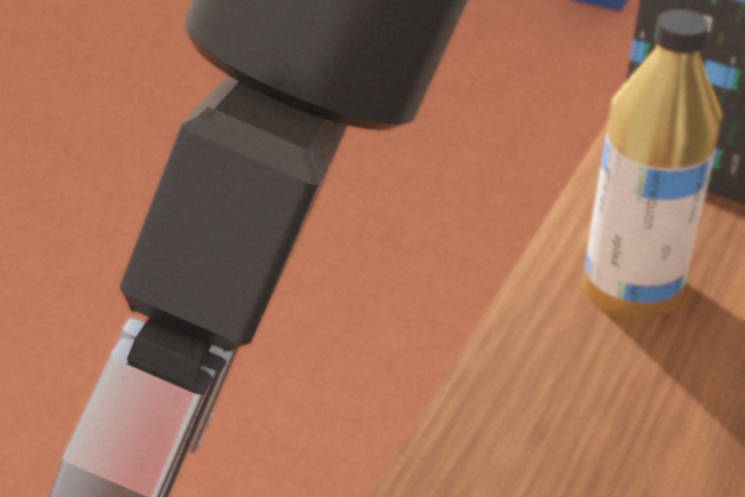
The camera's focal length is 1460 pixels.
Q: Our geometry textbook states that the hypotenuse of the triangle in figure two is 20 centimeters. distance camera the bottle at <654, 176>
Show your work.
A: Real span ≈ 21.2 cm
Edges: (625, 317), (686, 11)
Span in pixels = √((686 − 625)² + (317 − 11)²) = 312 px
Depth = focal length × real span ÷ span in pixels = 1460 × 21.2 ÷ 312 = 99.2 cm
